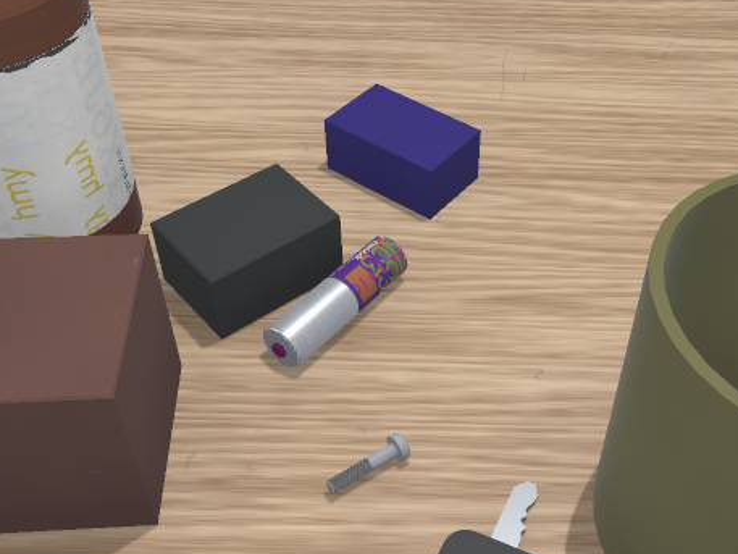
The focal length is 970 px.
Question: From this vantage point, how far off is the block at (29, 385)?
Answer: 21.5 centimeters

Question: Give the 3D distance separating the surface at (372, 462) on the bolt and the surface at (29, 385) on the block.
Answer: 8.6 centimeters

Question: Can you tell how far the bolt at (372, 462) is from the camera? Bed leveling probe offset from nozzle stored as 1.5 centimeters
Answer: 25.3 centimeters

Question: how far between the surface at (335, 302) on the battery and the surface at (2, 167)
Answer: 9.8 centimeters

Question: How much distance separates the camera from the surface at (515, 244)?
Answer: 31.8 centimeters

